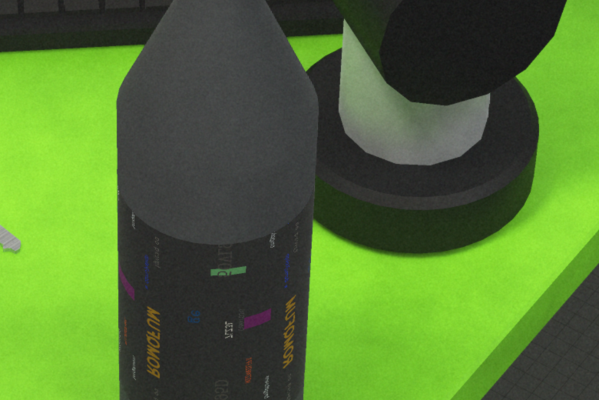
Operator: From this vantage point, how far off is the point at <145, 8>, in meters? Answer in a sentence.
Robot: It's about 1.45 meters away.
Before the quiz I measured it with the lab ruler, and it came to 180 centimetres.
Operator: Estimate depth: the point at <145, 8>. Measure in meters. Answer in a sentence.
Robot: The camera is 1.8 meters from the point at <145, 8>.
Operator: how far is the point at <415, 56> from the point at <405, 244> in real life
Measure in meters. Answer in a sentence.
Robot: I get 0.13 meters.
